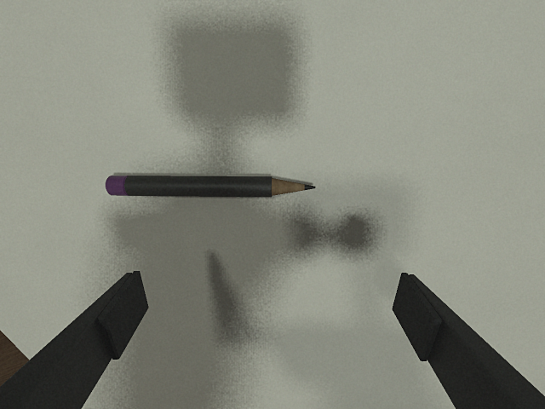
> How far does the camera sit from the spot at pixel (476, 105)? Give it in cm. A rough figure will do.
12
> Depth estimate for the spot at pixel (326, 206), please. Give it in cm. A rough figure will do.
14
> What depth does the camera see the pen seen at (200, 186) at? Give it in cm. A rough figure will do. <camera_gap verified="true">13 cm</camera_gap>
13
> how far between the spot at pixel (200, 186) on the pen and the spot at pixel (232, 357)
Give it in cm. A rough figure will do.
13
